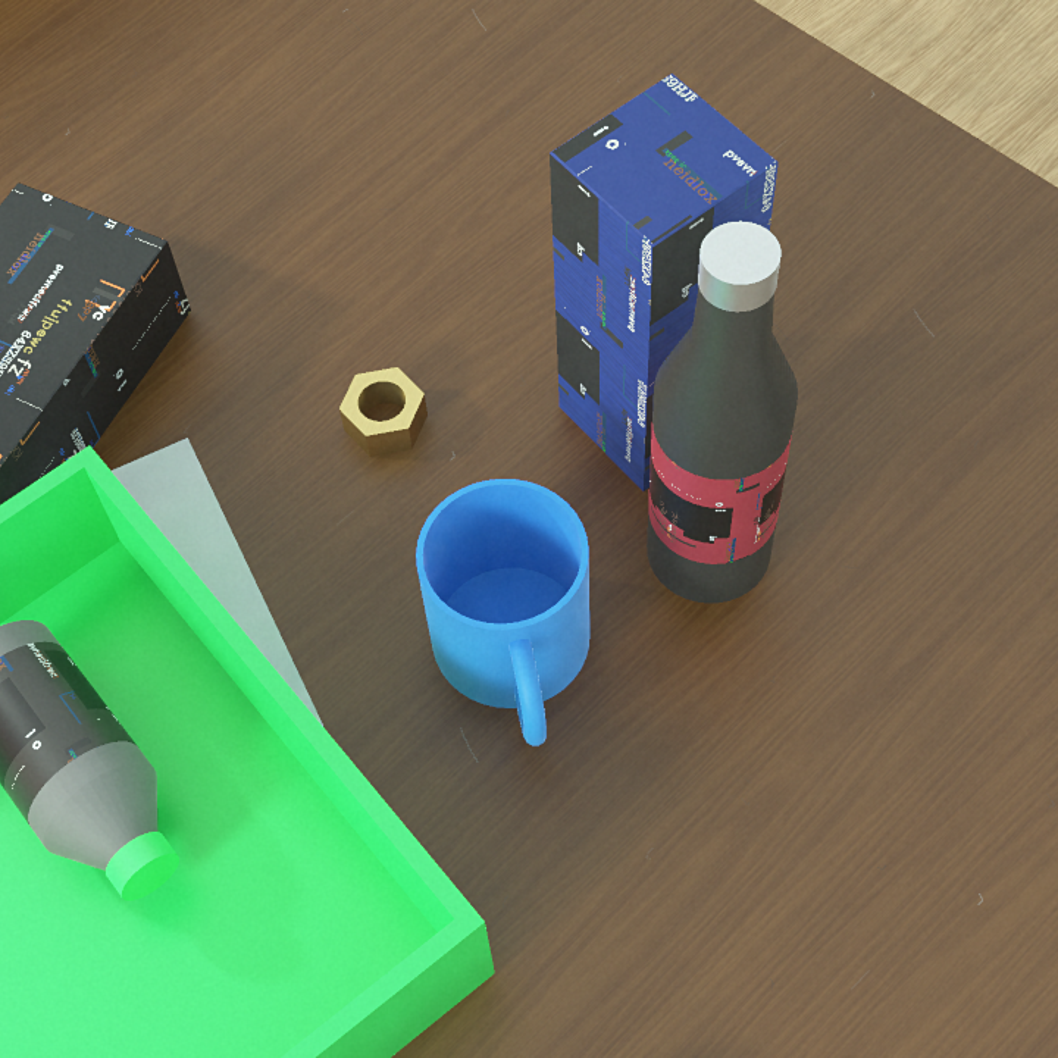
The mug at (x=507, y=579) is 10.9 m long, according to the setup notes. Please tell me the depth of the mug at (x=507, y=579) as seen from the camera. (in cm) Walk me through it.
10.9 m can't be right, so I'll go by the picture.
Real span ≈ 10.9 cm
Opposite edges: (502, 479), (502, 707)
Apparent span = 707 − 479 = 228 px
Focal length ≈ 1750 px
Distance from the camera = focal length × real span / apparent span = 1750 × 10.9 / 228 = 83.7 cm
